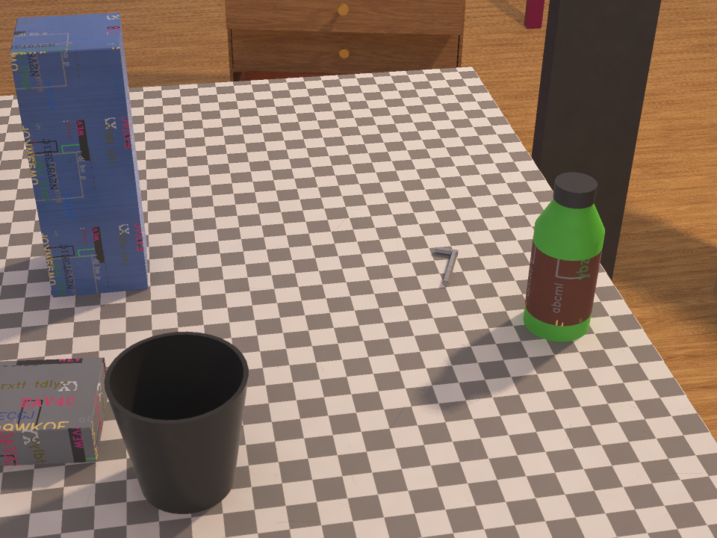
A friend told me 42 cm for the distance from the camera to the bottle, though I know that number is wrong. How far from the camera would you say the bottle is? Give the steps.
Actual size ~ 5.0 cm
Endpoints: (531, 252), (600, 261)
Size in the image = sqrt((600 - 531)**2 + (261 - 252)**2) = 70 px
Focal length ~ 1080 px
Depth = focal length * actual size / size in the image = 1080 * 5.0 / 70 = 77.1 cm
